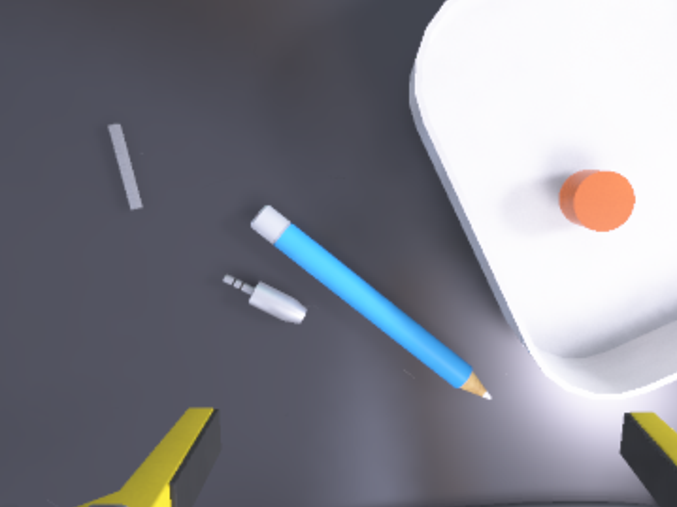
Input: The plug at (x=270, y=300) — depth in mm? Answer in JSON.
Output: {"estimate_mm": 240}
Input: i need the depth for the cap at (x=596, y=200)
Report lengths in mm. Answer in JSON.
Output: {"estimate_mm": 211}
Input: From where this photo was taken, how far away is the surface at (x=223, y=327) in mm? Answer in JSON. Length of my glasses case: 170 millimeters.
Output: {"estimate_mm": 254}
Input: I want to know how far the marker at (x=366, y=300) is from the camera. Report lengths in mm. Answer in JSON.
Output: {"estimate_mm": 235}
